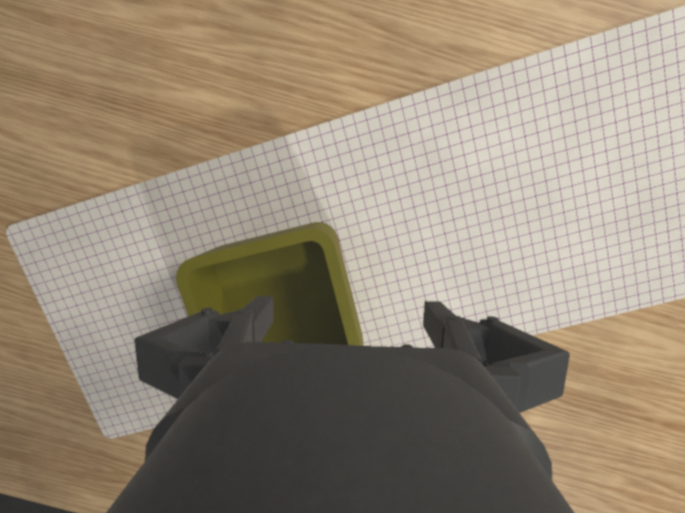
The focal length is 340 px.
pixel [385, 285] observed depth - 27 centimetres
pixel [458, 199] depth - 26 centimetres
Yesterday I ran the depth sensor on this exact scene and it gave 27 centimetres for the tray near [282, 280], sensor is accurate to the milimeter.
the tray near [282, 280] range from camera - 27 centimetres
